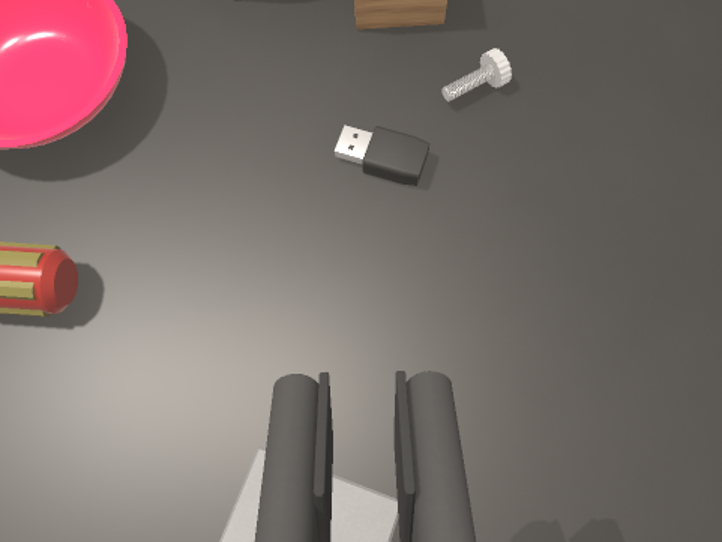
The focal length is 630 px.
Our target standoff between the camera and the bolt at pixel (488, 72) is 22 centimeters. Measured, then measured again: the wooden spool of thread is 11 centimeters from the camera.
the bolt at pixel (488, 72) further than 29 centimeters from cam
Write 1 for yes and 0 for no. 0
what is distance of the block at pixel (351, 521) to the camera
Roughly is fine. 16 centimeters
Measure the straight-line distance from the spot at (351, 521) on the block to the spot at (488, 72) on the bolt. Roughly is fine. 17 centimeters
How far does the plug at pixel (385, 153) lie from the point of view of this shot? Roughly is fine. 24 centimeters
